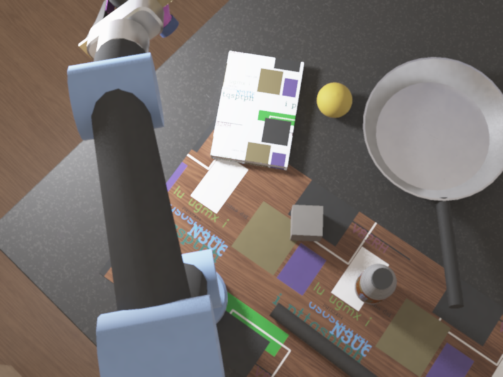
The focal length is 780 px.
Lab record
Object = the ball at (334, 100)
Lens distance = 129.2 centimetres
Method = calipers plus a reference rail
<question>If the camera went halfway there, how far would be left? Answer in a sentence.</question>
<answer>Going by the figure you gave, it's 64.6 centimetres.</answer>
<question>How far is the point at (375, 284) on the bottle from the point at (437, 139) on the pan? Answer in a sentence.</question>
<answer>Measured in 3D, the distance from the point at (375, 284) on the bottle to the point at (437, 139) on the pan is 31.3 centimetres.</answer>
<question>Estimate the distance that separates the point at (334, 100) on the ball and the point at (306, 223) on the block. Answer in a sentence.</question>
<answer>The direct distance between the point at (334, 100) on the ball and the point at (306, 223) on the block works out to 21.3 centimetres.</answer>
